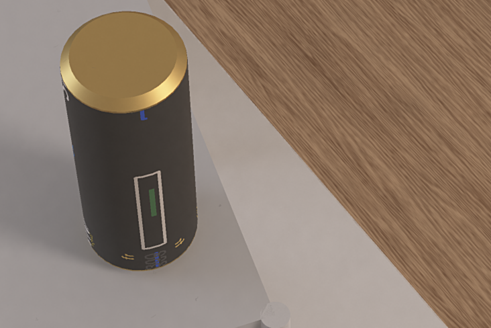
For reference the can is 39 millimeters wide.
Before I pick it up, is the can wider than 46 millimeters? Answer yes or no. no
